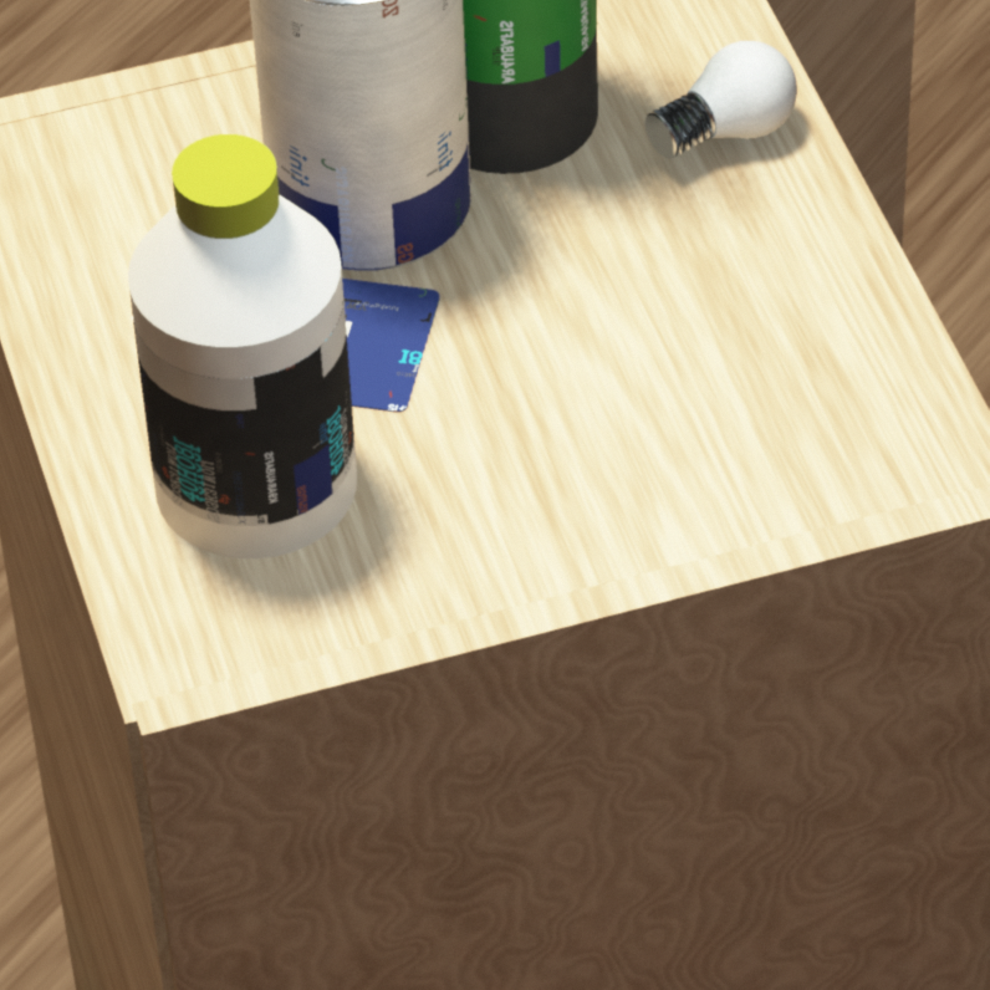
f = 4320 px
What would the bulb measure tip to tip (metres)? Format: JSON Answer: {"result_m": 0.05}
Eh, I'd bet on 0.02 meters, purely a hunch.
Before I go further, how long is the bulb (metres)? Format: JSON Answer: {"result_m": 0.05}
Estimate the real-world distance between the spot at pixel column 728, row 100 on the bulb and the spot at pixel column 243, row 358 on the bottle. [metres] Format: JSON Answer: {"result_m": 0.24}
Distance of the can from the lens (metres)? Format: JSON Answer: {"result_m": 1.32}
